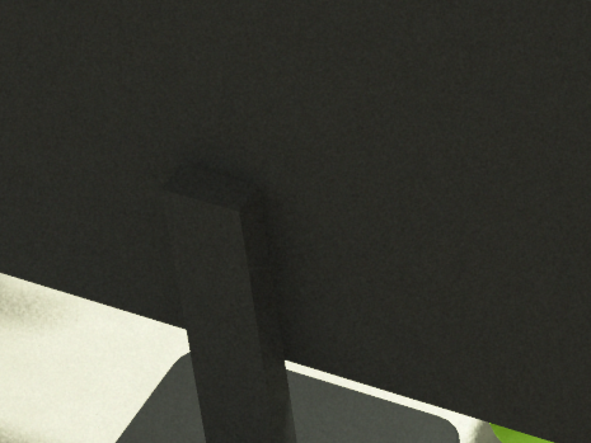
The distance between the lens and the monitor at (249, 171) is 2.02 m.
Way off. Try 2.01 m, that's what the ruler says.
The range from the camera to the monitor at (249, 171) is 2.01 m.
